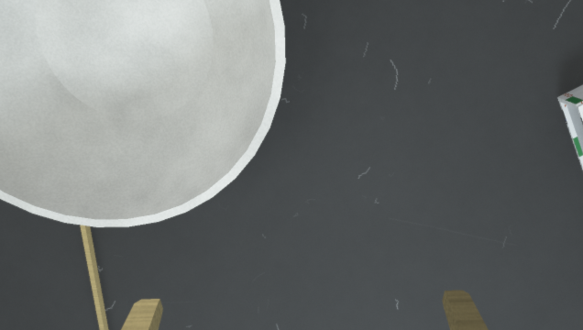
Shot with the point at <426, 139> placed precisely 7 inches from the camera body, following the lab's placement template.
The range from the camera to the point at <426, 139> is 7 inches.
